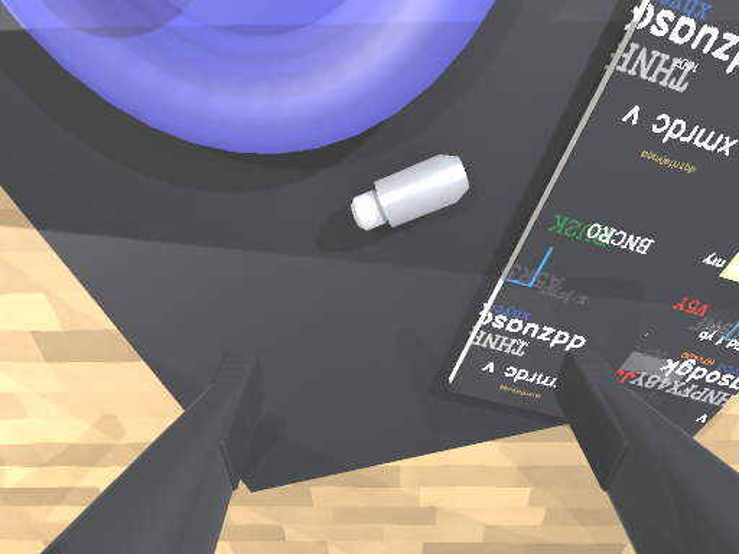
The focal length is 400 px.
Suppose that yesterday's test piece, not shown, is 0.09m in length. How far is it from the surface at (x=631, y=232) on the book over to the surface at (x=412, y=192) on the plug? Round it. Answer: roughly 0.11m
